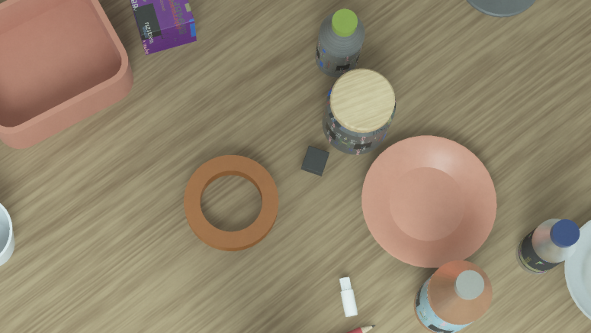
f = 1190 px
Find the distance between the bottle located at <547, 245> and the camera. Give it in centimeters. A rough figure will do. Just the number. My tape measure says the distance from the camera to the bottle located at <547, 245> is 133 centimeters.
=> 133
